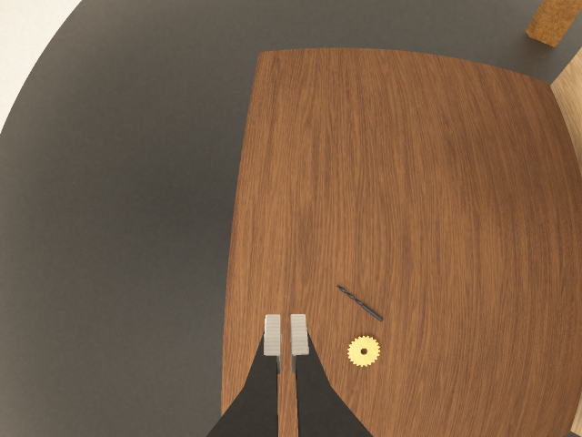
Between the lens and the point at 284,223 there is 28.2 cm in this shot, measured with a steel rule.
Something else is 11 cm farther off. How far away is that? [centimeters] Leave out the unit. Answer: 39.2
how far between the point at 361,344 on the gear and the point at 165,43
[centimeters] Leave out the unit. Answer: 164.4
